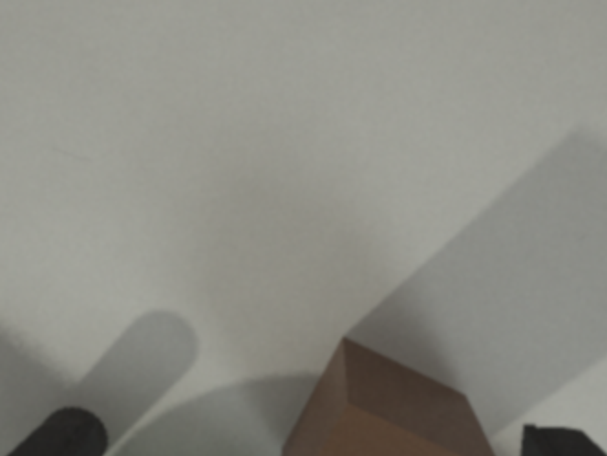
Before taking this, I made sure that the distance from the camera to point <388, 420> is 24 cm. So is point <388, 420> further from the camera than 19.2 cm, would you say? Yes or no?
yes
